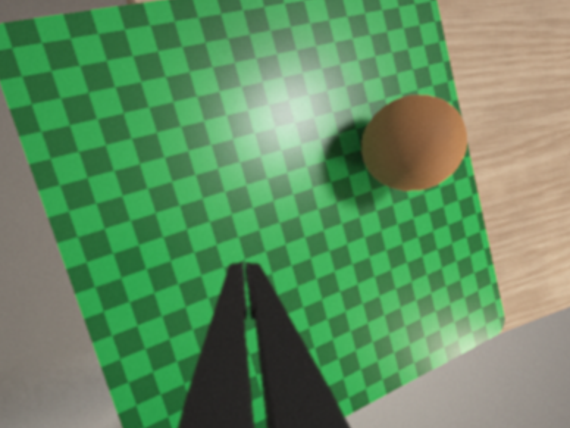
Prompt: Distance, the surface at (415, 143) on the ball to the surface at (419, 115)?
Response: around 2cm

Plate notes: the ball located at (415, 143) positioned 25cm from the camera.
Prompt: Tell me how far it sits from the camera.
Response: 25cm

